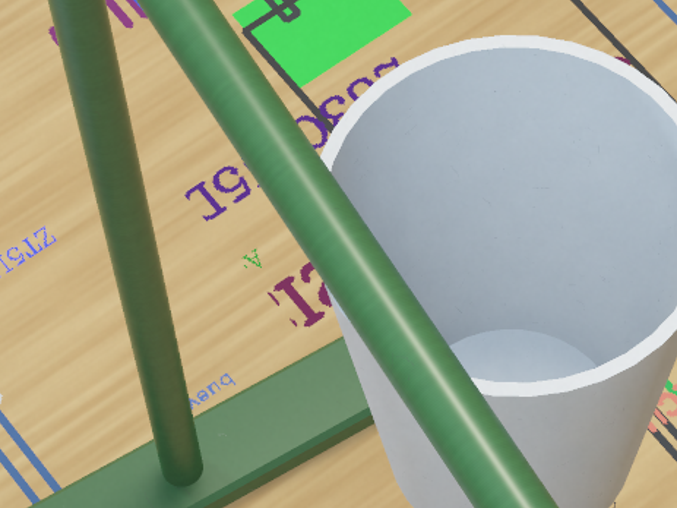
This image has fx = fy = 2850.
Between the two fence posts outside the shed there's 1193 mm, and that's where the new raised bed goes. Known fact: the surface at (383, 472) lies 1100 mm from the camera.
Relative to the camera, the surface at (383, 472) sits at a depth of 1100 mm.
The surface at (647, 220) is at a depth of 716 mm.
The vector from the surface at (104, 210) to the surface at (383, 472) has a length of 240 mm.
